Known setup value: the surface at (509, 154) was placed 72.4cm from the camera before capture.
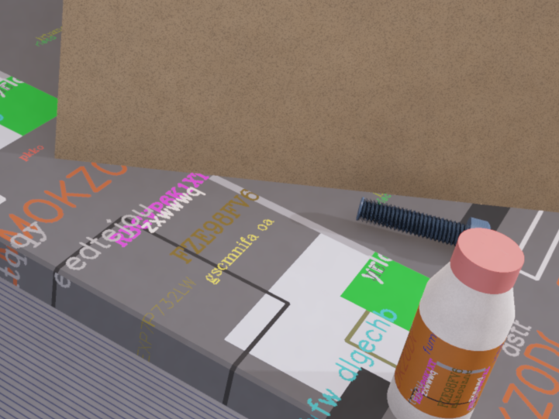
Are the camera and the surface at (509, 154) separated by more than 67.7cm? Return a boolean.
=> true
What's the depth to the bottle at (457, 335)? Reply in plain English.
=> The bottle at (457, 335) has a depth from the camera of 50.1cm.
